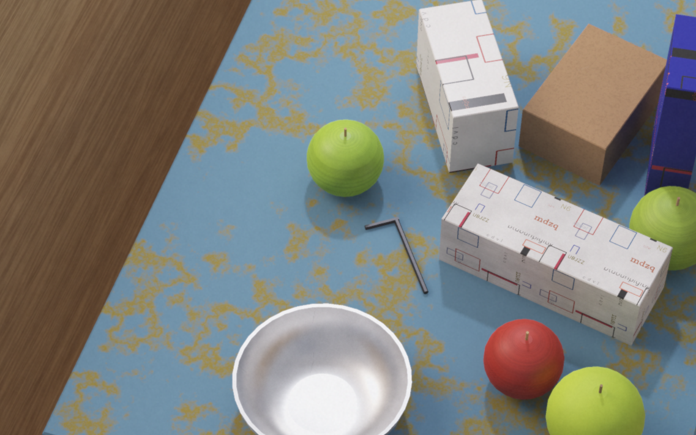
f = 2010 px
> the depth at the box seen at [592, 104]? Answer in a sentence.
Measured from the camera, the box seen at [592, 104] is 1.84 m away.
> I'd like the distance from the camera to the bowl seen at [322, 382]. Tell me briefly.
The bowl seen at [322, 382] sits 1.72 m from the camera.
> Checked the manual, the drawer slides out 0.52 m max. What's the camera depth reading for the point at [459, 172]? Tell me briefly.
The depth of the point at [459, 172] is 1.86 m.
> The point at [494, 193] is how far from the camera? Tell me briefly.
The depth at the point at [494, 193] is 1.77 m.
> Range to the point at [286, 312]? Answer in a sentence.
The point at [286, 312] has a depth from the camera of 1.72 m.
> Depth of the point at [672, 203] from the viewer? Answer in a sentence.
The range from the camera to the point at [672, 203] is 1.76 m.
